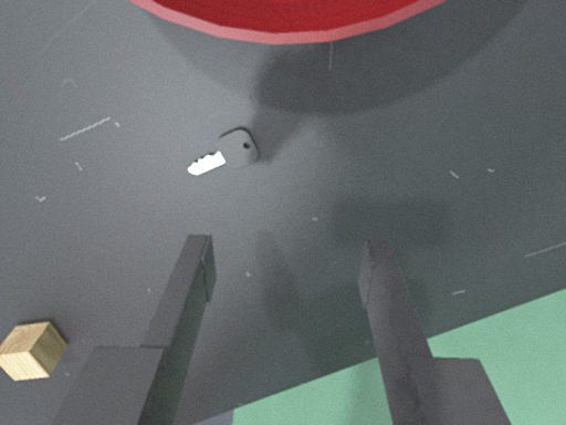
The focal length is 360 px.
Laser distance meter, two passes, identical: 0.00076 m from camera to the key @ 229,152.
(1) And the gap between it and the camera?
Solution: That 0.00076 m doesn't fit this picture. I'd estimate 0.203 m.
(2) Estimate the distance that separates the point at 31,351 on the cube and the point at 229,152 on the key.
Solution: 0.211 m.
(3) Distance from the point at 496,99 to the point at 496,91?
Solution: 0.004 m.
